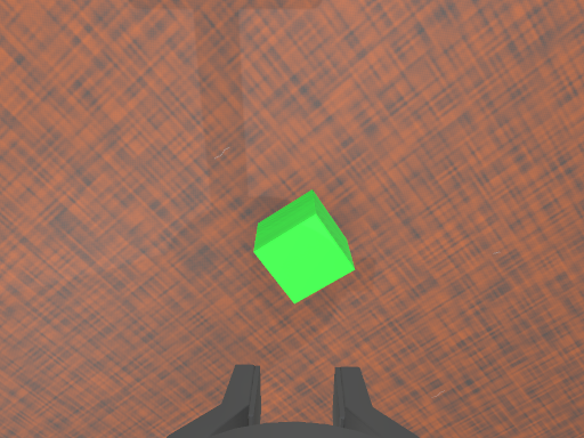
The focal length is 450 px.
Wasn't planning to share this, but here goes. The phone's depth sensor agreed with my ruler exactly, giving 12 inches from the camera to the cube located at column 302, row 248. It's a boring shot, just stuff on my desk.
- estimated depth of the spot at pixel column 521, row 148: 13 inches
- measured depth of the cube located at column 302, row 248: 12 inches
